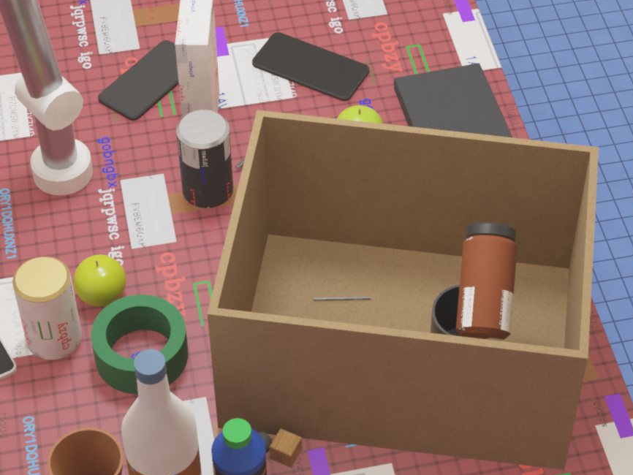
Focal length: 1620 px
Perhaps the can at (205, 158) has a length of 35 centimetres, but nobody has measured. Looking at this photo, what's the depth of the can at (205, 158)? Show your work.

Physical span ≈ 13.0 cm
Opposite edges: (201, 110), (209, 207)
Span in pixels = √((209 − 201)² + (207 − 110)²) = 97 px
Distance from the camera = focal length × physical span / span in pixels = 1620 × 13.0 / 97 = 217.1 cm
